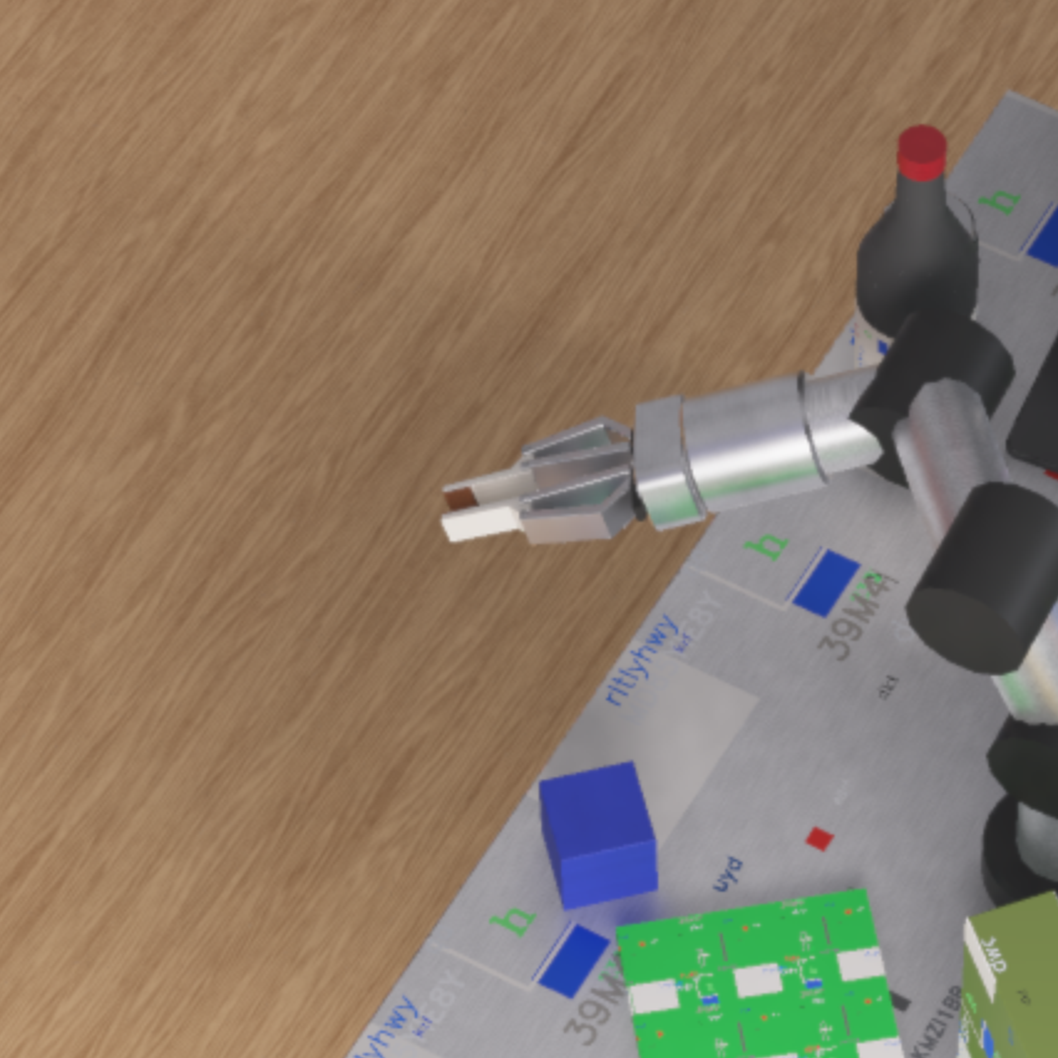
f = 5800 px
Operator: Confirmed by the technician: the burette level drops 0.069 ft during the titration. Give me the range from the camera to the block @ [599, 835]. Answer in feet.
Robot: 11 ft
